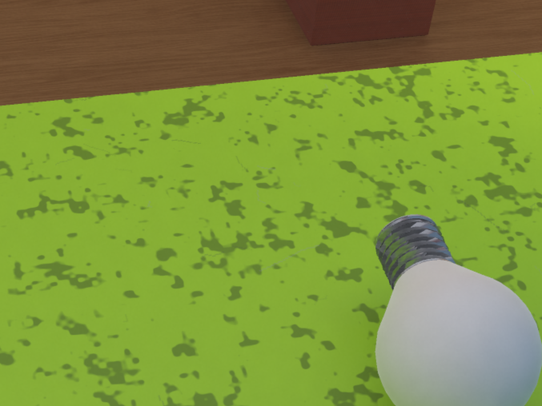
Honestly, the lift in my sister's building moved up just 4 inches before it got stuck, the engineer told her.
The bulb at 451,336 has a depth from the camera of 16 inches.
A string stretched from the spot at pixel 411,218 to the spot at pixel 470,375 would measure 3 inches.
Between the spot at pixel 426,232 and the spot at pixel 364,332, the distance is 2 inches.
